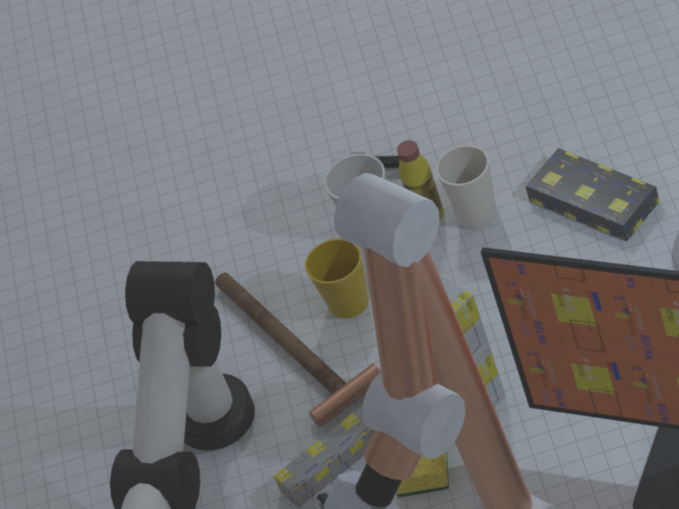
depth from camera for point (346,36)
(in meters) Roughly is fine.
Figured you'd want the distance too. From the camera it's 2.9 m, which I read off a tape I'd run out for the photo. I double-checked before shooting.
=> 2.9
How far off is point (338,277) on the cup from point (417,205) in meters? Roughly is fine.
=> 0.7
